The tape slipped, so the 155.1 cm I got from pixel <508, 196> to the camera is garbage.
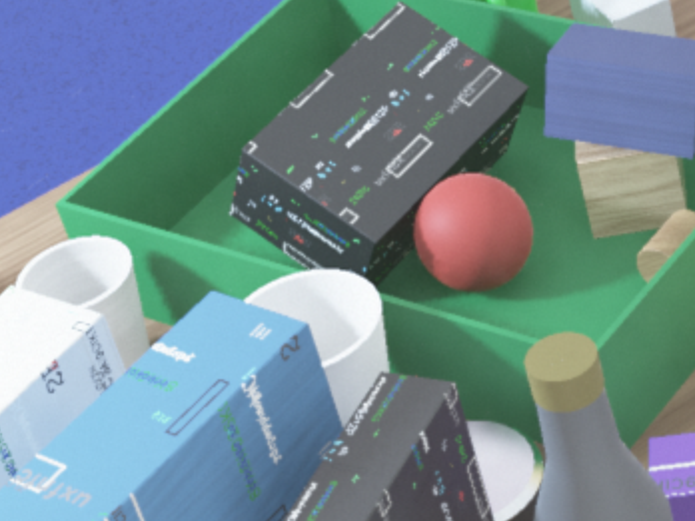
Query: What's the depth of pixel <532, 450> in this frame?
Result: About 124.7 cm.
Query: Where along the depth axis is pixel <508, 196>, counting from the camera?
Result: About 137.8 cm.
